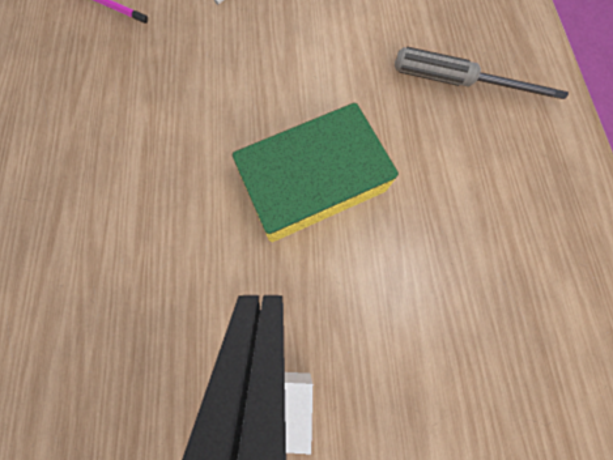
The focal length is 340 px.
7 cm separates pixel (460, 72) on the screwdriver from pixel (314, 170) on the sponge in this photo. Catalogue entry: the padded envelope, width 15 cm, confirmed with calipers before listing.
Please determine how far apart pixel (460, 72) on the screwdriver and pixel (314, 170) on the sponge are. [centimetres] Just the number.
7
